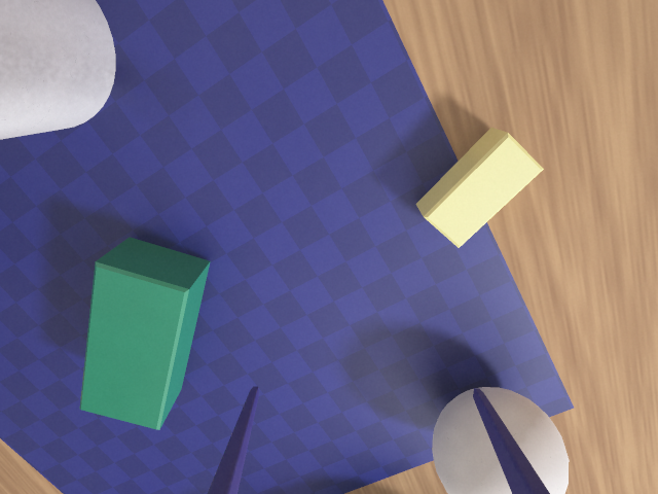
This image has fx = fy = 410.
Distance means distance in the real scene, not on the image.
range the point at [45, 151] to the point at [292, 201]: 12.3 cm
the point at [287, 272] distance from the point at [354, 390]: 8.7 cm
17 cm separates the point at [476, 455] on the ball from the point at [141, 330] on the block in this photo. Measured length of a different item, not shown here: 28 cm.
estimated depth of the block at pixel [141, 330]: 19.5 cm
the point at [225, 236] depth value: 21.2 cm
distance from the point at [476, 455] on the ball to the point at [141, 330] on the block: 17 cm
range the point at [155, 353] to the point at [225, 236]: 6.7 cm
